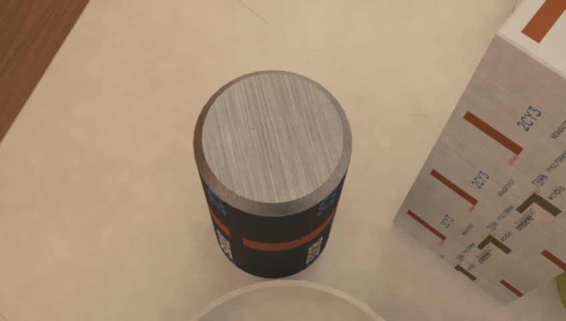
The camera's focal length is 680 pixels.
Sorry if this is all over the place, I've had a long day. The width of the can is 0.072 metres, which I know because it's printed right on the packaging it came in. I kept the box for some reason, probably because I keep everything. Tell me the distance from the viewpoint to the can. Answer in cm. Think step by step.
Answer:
Physical size = 7.2 cm (as stated)
Edges: (204, 192), (351, 152)
Apparent size = √((351 - 204)² + (192 - 152)²) = 152 px
Distance from the camera = focal length × physical size / apparent size = 680 × 7.2 / 152 = 32.2 cm
